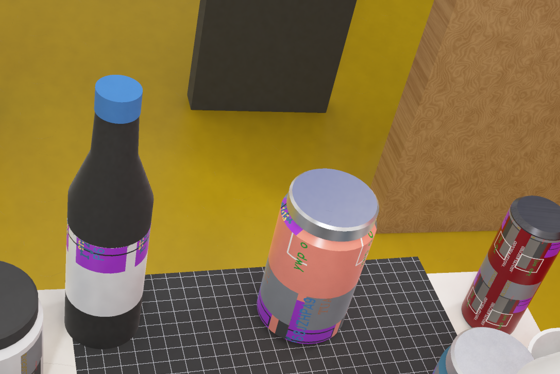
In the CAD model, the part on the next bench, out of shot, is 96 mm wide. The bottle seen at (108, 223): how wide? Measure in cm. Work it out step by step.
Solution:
Depth ≈ 60.9 cm
Endpoints: (67, 210), (151, 213)
Apparent size = √((151 − 67)² + (213 − 210)²) = 84 px
Focal length ≈ 860 px
True size = depth × apparent size / focal length = 60.9 × 84 / 860 = 5.9 cm
